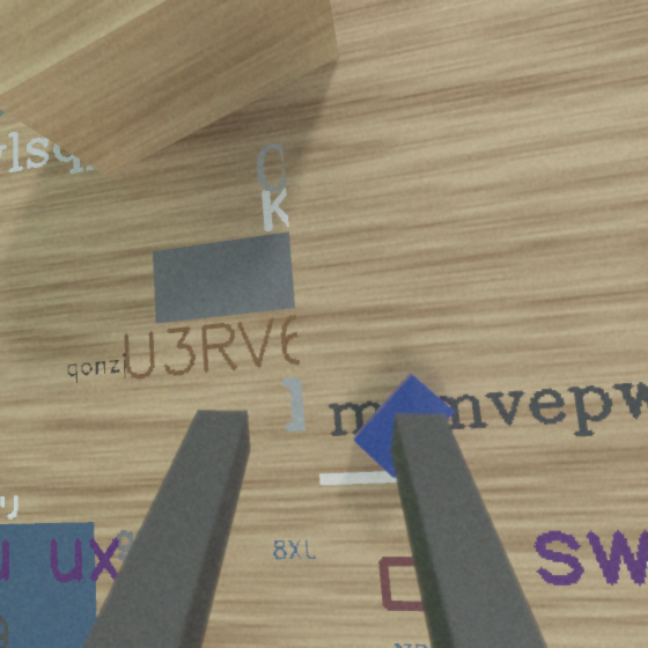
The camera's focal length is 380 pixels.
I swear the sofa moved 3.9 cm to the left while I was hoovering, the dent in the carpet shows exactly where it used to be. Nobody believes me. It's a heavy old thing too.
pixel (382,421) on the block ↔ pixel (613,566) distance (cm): 10
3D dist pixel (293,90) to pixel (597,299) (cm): 15.9
